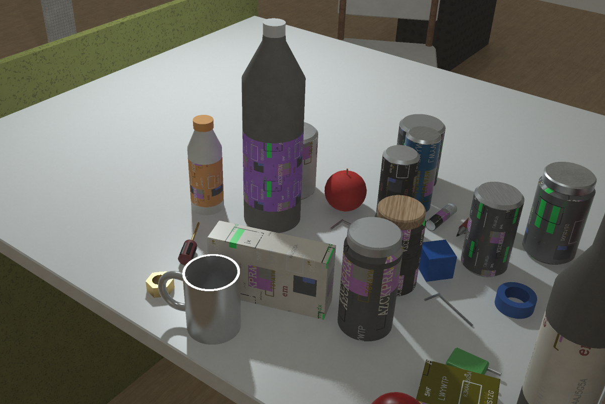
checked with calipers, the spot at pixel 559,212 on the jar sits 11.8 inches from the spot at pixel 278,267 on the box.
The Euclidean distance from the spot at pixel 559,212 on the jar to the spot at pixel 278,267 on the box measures 11.8 inches.
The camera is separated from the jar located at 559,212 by 28.3 inches.
